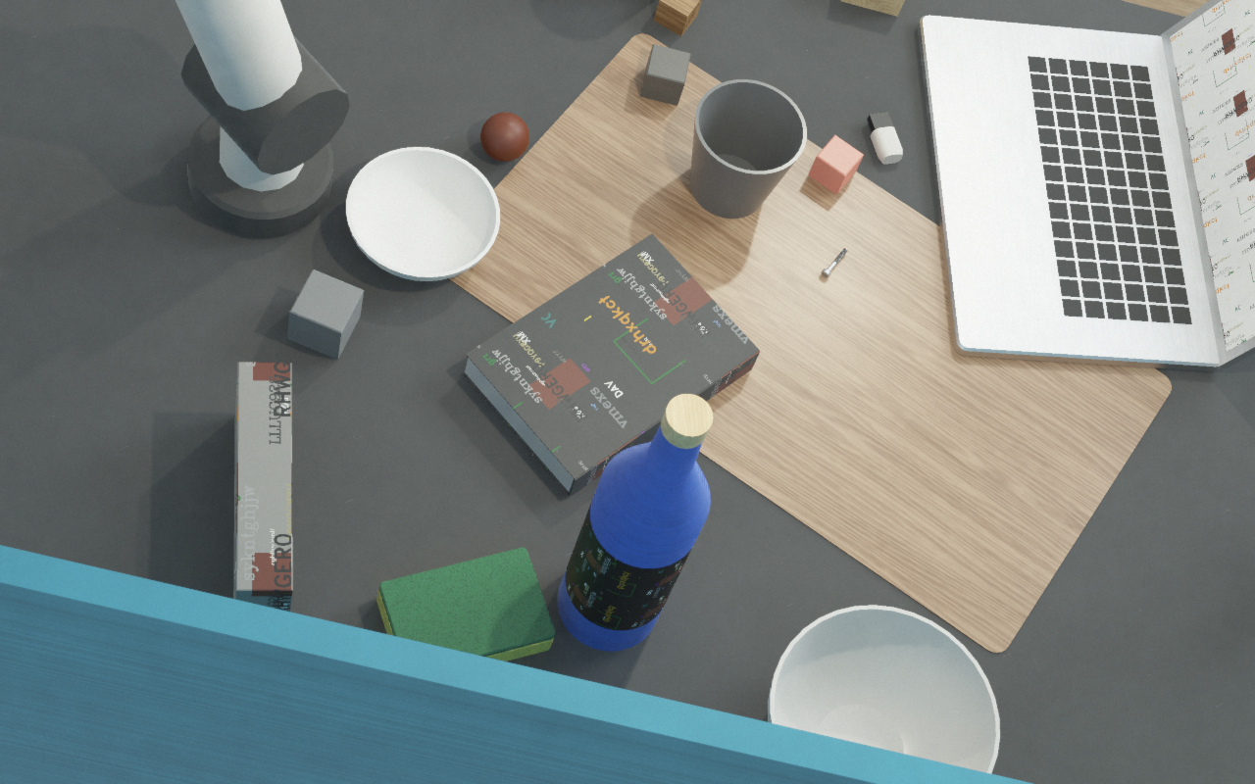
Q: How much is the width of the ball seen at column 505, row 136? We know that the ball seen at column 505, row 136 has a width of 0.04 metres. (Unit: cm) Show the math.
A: Real span = 4.0 cm (as stated)
Answer: 4.0 cm
